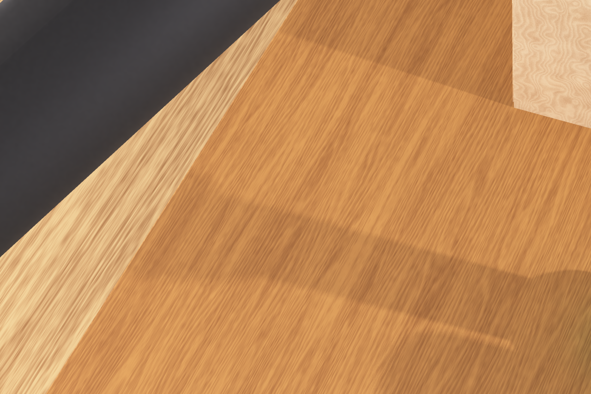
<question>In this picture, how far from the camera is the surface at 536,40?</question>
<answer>1022 mm.</answer>
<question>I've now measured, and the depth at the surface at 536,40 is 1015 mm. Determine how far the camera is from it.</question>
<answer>1015 mm.</answer>
